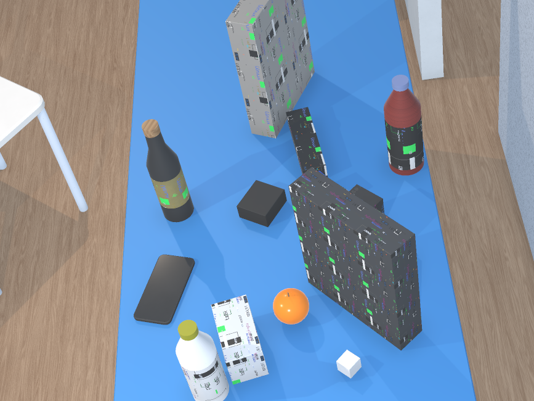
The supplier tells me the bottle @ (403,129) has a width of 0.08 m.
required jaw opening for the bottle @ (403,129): 0.08 m
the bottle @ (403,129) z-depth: 2.23 m
